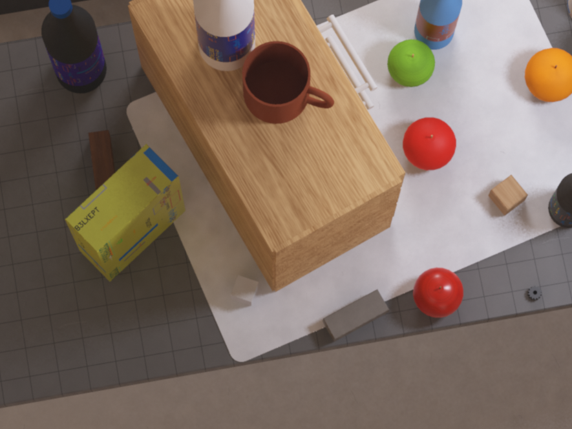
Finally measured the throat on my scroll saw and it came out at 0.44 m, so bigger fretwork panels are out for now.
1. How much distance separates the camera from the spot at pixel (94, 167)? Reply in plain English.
That's 2.91 m.
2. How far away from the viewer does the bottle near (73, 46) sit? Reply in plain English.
About 2.78 m from the camera.
